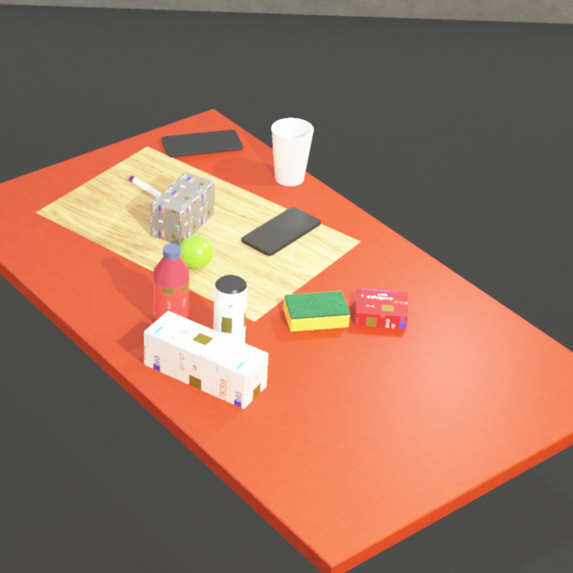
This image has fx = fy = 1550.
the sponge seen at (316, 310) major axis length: 0.11 metres
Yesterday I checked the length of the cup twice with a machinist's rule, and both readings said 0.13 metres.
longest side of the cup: 0.13 metres
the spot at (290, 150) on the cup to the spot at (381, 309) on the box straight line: 0.45 metres
